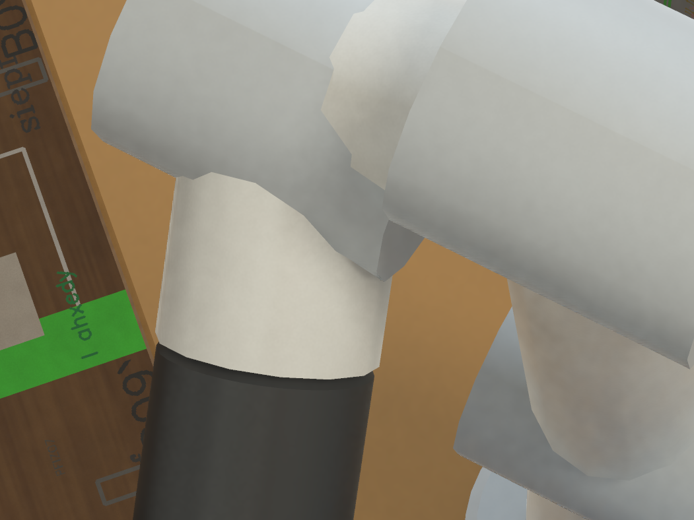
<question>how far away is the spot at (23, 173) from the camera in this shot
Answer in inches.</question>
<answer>87.3in</answer>
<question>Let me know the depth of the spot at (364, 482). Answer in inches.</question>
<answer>55.2in</answer>
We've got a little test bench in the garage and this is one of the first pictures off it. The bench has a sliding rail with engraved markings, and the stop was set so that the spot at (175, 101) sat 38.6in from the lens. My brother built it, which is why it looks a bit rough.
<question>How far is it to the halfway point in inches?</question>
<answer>19.3in</answer>
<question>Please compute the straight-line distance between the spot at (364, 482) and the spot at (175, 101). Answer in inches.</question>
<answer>17.8in</answer>
